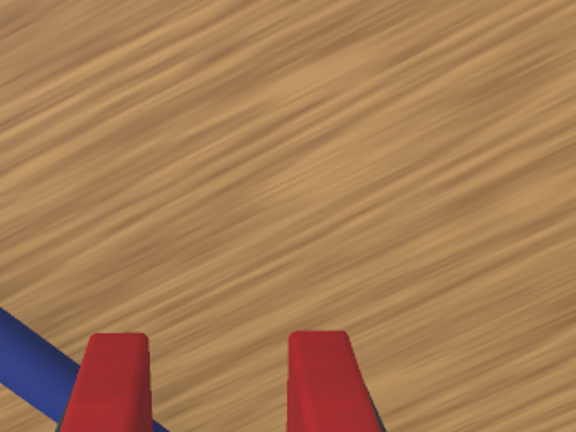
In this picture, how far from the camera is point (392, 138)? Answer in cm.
9.3
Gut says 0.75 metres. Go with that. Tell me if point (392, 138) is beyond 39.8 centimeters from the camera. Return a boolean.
false
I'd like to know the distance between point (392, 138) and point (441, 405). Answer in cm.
3.9
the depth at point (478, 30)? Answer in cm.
9
